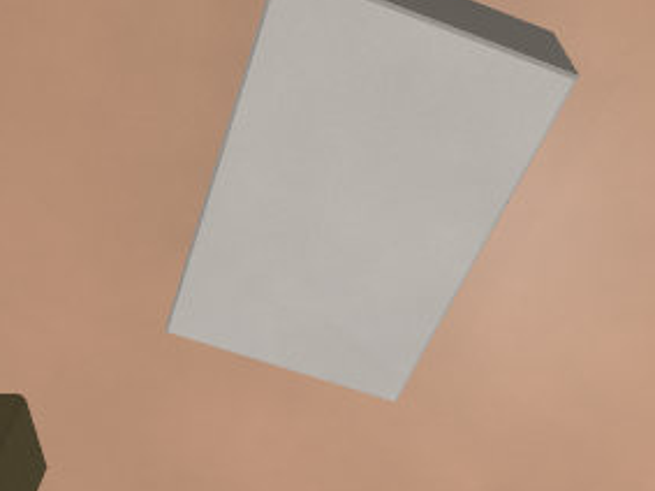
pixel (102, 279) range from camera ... 8 inches.
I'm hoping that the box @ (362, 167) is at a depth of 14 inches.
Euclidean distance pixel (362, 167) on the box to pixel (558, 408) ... 4.2 inches.
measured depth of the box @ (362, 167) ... 6 inches.
